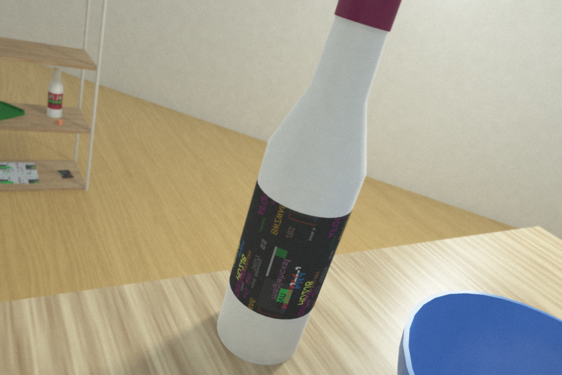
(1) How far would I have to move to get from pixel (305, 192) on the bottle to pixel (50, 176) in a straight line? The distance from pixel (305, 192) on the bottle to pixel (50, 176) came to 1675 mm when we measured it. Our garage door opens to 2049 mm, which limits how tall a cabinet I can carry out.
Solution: 1675 mm
